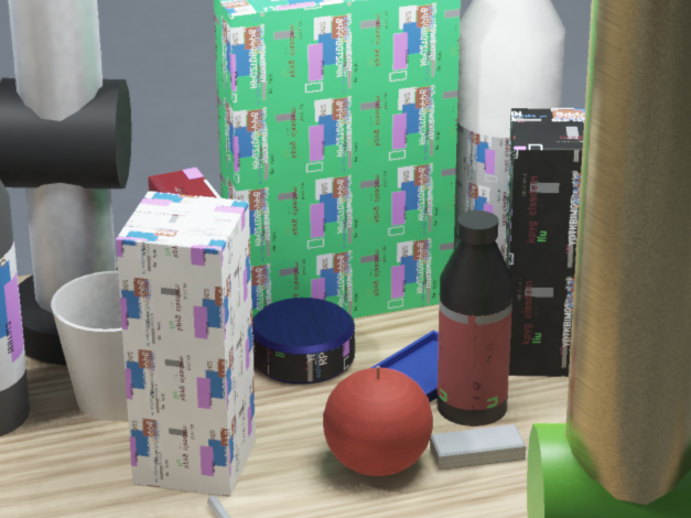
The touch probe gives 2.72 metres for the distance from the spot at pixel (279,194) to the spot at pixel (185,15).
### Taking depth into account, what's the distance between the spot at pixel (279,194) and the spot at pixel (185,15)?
2.72 metres, as you mentioned.

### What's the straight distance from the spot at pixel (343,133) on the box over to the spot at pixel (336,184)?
Straight line: 0.04 metres.

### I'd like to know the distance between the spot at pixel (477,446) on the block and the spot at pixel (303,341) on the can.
It comes to 0.18 metres.

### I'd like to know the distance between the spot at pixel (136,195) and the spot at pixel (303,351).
I get 1.99 metres.

